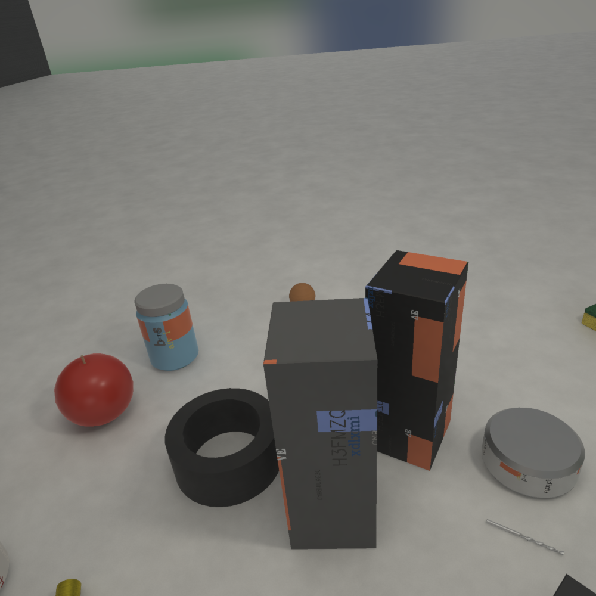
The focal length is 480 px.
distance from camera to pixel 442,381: 42.7 cm.
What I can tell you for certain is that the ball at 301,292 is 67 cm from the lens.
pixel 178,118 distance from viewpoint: 202.7 cm.
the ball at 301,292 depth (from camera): 67 cm.
